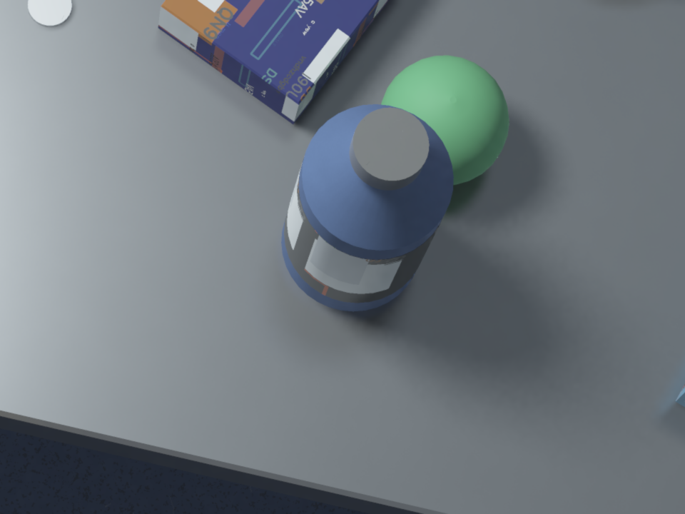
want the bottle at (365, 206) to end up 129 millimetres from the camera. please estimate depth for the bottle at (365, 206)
1107 millimetres
